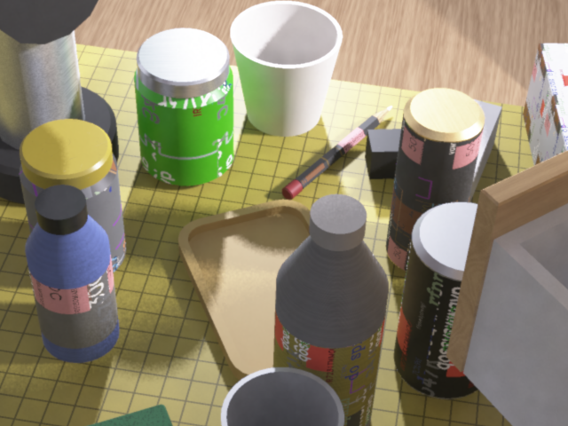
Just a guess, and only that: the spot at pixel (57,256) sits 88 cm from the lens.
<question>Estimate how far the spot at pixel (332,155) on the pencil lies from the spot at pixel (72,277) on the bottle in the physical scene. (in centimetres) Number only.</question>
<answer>27</answer>
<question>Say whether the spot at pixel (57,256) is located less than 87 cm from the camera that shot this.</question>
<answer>Yes</answer>
